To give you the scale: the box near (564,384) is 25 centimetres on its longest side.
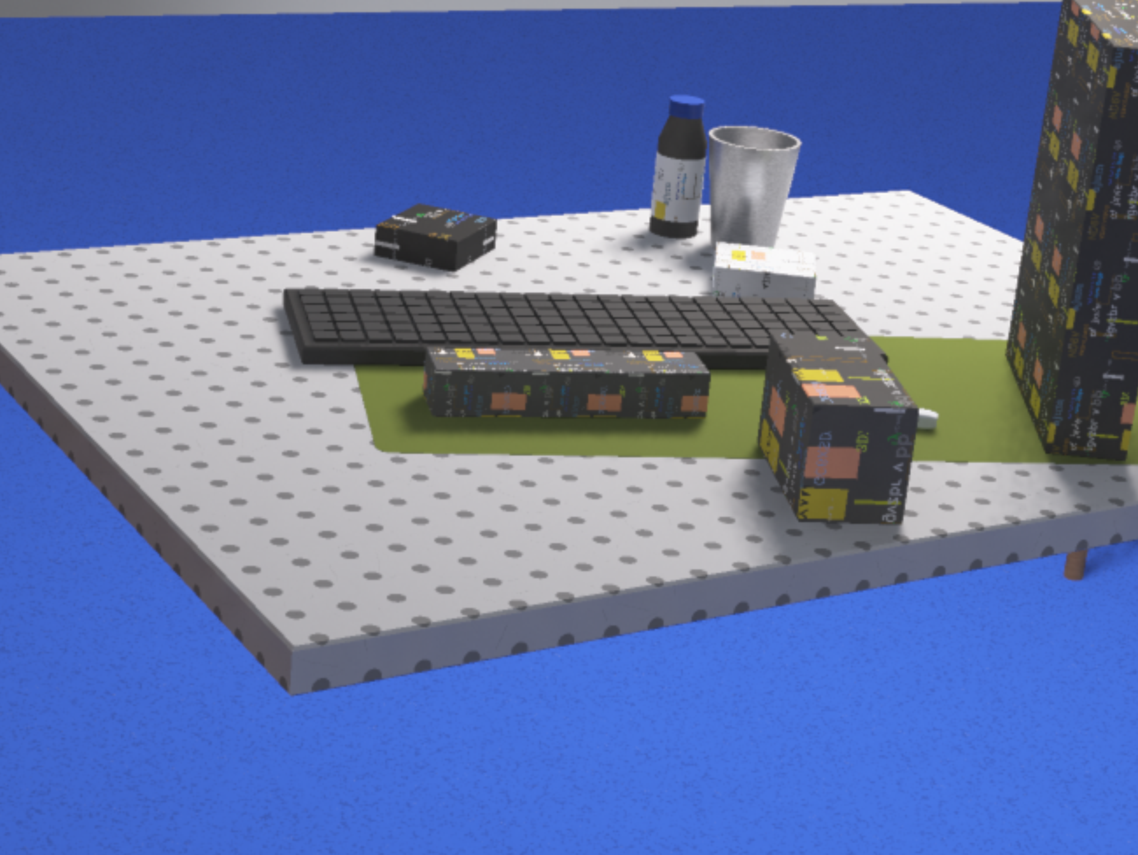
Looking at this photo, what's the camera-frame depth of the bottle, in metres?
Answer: 2.57 m.
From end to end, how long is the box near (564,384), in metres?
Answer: 0.25 m.
